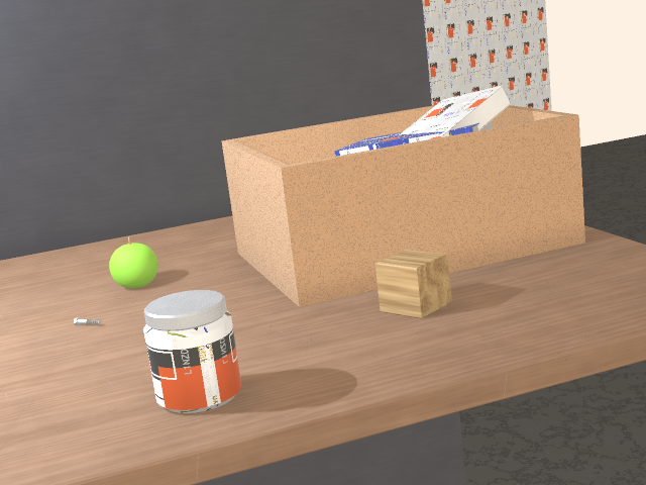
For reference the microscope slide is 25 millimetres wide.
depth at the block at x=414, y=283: 1041 millimetres
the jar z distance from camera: 858 millimetres
